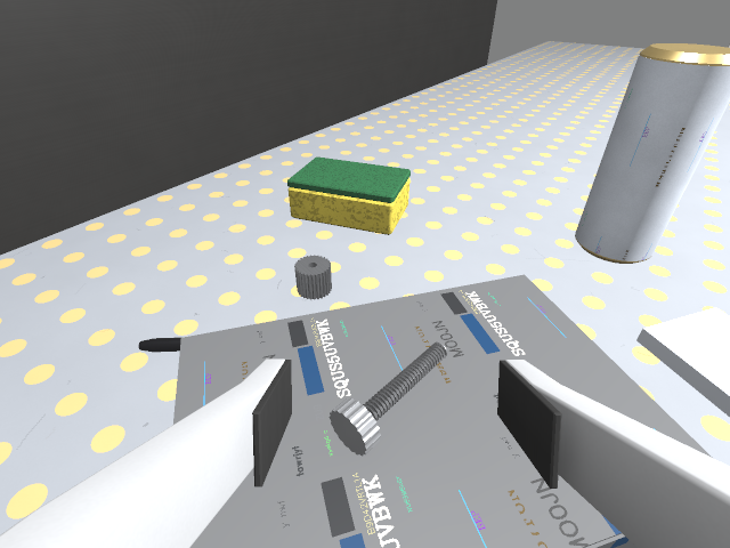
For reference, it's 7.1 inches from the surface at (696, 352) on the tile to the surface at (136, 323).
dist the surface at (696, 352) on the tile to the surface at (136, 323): 7.1 inches
